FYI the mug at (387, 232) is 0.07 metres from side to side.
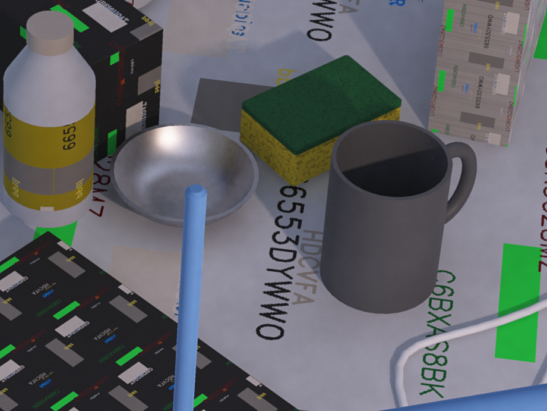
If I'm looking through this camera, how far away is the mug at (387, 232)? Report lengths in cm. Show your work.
Physical span = 7.0 cm, as given
Endpoints: (327, 195), (442, 237)
Span in pixels = √((442 - 327)² + (237 - 195)²) = 122 px
Focal length ≈ 2750 px
Distance = focal length · physical span / span in pixels = 2750 · 7.0 / 122 = 157.8 cm
